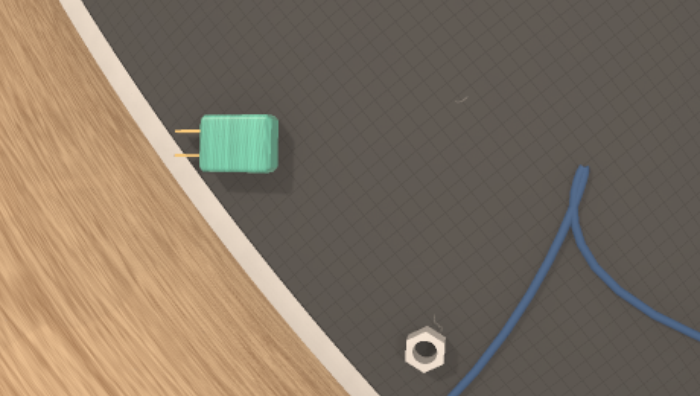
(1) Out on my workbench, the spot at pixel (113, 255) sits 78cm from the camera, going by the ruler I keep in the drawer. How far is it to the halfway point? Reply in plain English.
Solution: That would be 39cm.
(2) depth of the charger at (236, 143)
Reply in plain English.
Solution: It's 28.3cm away.
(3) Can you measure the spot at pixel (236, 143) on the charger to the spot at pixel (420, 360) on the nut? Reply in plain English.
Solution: 14.3cm
